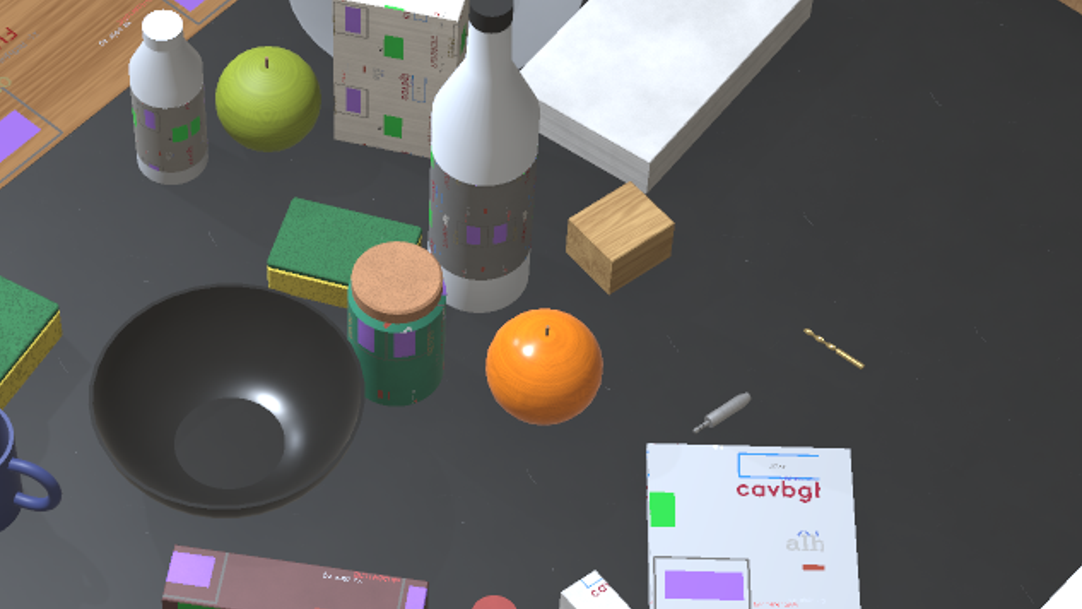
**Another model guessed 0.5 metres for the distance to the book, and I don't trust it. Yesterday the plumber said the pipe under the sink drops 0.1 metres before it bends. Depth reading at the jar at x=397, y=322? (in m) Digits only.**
2.2

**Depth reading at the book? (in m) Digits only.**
2.2

